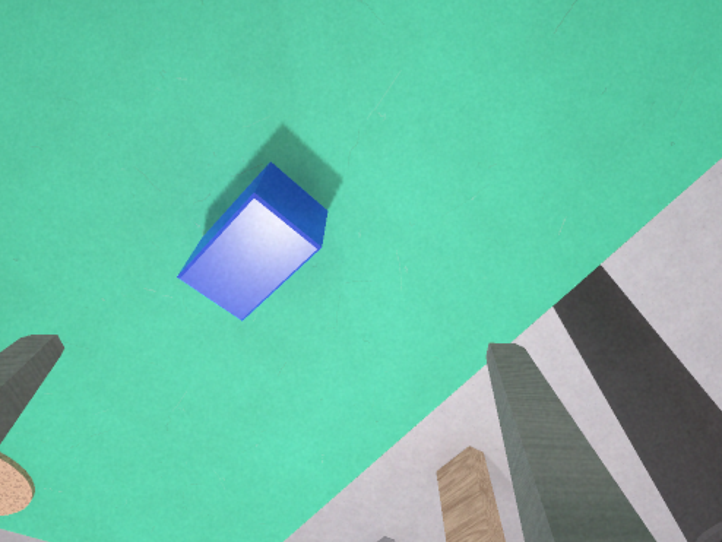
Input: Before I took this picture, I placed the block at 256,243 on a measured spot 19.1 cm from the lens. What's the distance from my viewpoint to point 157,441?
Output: 32.9 cm.
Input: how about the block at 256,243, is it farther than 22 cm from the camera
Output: No.
